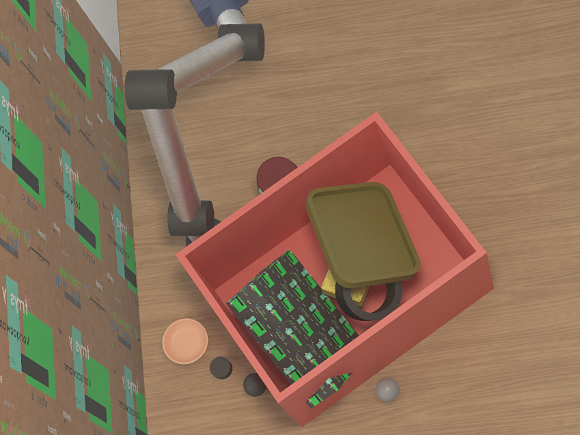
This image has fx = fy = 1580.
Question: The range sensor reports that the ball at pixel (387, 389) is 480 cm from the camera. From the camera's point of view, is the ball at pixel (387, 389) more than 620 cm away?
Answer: nope

